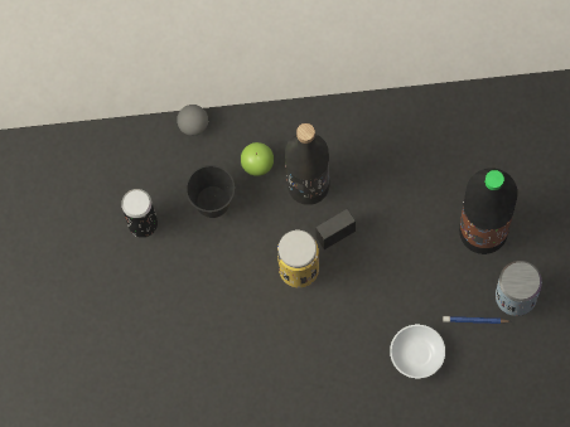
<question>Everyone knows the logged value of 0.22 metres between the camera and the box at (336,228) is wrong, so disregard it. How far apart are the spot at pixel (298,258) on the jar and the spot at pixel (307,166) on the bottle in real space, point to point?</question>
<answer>Roughly 0.16 metres.</answer>
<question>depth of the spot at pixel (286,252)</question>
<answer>Roughly 3.9 metres.</answer>
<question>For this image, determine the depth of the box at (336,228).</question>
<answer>Roughly 3.99 metres.</answer>
